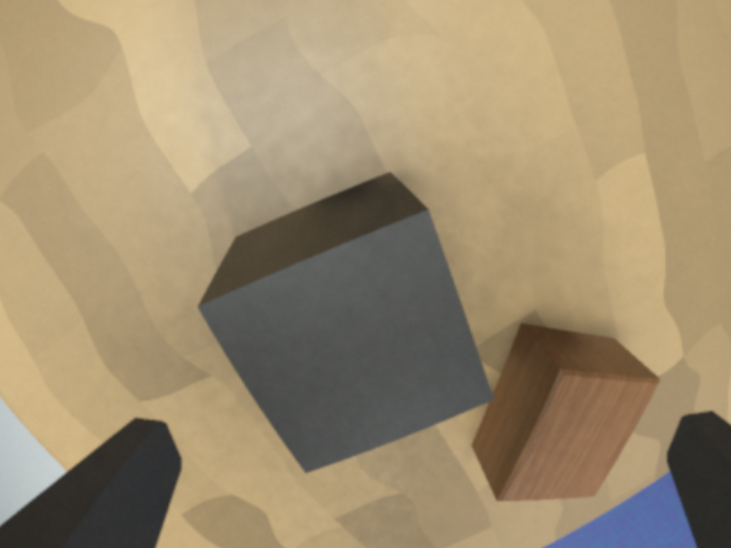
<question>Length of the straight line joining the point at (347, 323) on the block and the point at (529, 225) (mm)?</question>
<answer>around 87 mm</answer>
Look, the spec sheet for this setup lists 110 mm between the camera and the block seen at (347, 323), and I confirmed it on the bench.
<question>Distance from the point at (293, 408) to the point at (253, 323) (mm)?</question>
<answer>around 26 mm</answer>
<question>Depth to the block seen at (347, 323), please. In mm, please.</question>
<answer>110 mm</answer>
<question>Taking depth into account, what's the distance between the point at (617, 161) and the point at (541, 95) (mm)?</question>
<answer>around 42 mm</answer>
